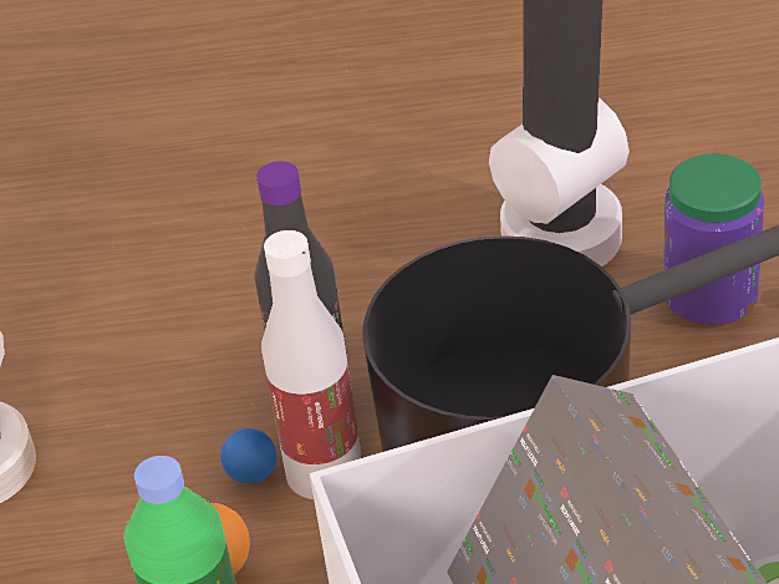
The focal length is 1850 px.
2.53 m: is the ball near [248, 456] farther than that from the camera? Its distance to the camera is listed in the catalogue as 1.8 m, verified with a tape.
no
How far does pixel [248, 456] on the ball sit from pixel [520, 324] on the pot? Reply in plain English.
A string stretched from pixel [520, 324] on the pot to pixel [248, 456] on the ball would measure 0.33 m.
